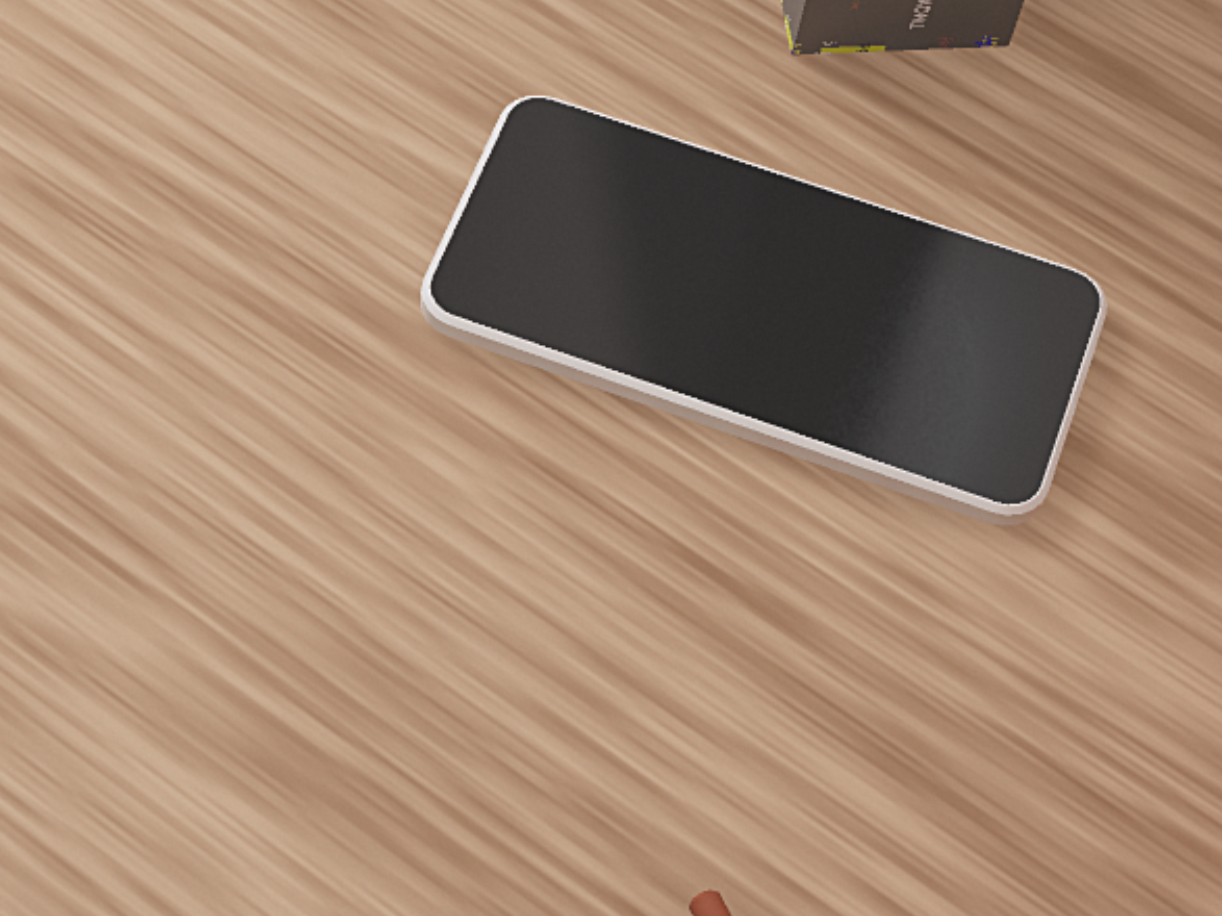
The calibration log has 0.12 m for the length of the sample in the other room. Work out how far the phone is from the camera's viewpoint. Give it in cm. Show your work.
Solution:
Real span: about 15.6 cm
Edge pixels: (459, 205), (1073, 410)
Span in pixels = sqrt((1073 - 459)^2 + (410 - 205)^2) = 647 px
Focal length: about 3200 px
Distance = focal length * real span / span in pixels = 3200 * 15.6 / 647 = 77.2 cm
